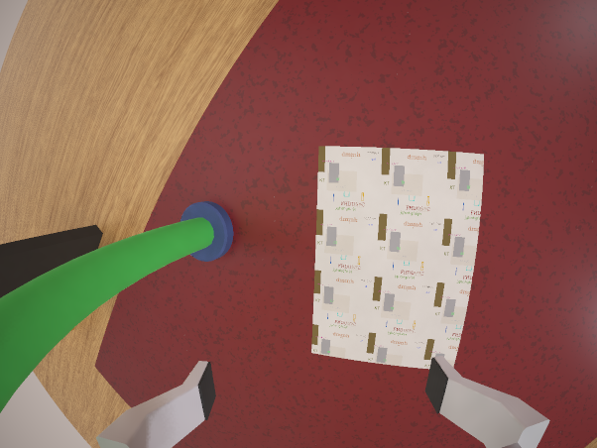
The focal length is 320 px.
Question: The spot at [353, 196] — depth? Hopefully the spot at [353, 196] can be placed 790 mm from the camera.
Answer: 402 mm

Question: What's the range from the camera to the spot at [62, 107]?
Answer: 1964 mm

